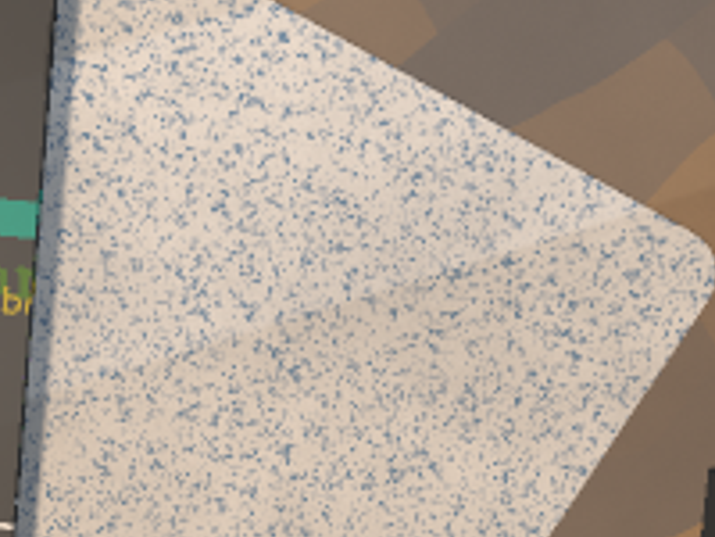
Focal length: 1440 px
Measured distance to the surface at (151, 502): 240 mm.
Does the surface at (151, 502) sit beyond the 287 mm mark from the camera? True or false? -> false
